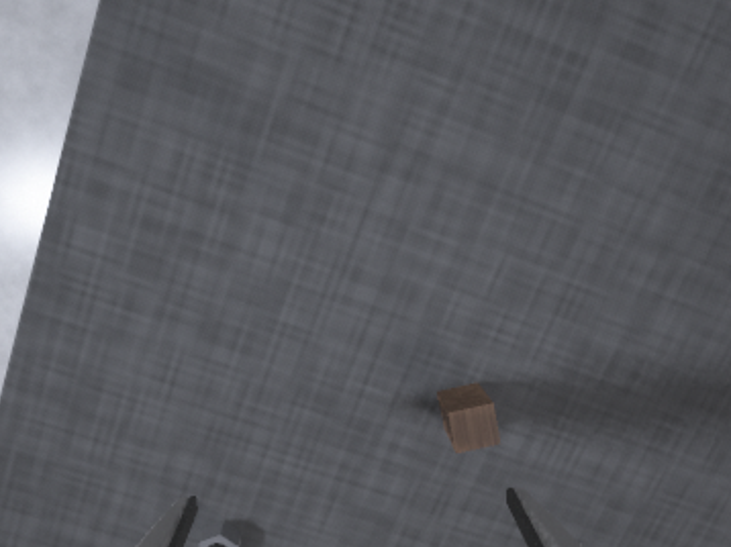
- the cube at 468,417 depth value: 17.6cm
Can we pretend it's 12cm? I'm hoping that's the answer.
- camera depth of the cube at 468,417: 17.6cm
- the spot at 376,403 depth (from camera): 19cm
